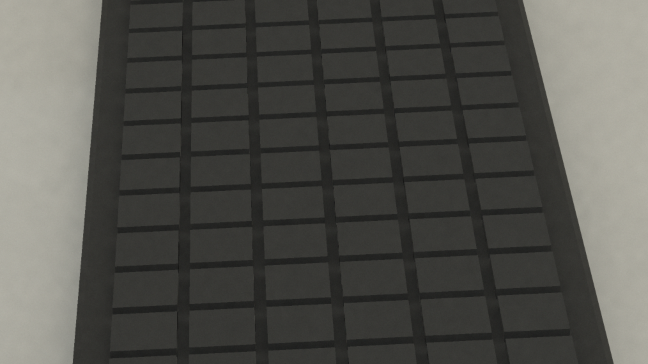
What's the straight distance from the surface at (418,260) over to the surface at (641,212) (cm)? 8 centimeters.
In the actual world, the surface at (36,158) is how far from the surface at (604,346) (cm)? 19.4 centimeters.
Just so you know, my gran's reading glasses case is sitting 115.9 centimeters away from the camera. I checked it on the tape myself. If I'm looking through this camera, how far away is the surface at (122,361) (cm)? 58.5 centimeters.
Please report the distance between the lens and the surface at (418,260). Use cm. 62 centimeters.
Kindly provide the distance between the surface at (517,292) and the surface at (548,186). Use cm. 5.5 centimeters.
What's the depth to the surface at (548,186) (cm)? 65.5 centimeters.
